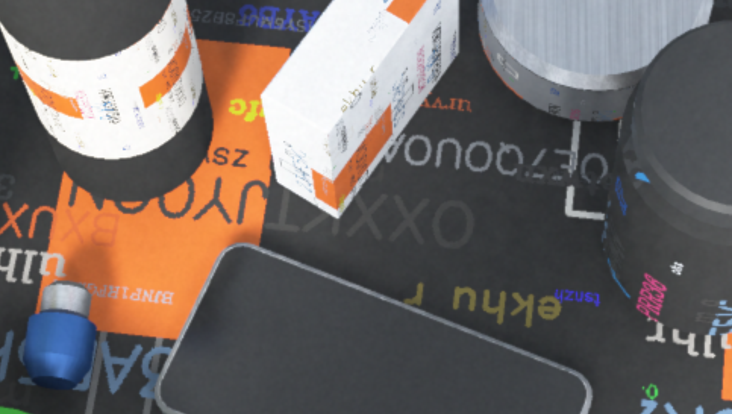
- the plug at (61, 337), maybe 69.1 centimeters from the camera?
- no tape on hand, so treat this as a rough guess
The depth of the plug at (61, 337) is 71.7 centimeters.
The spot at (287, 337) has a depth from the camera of 73 centimeters.
